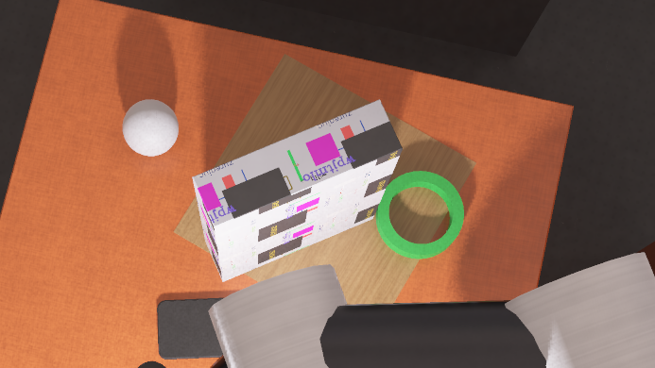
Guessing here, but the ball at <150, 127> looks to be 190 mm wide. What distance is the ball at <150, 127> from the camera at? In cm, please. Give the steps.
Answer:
Actual size ≈ 6.5 cm
Edge pixels: (125, 115), (175, 140)
Size in the image = √((175 − 125)² + (140 − 115)²) = 56 px
Focal length ≈ 1160 px
Depth = focal length × actual size / size in the image = 1160 × 6.5 / 56 = 134.6 cm
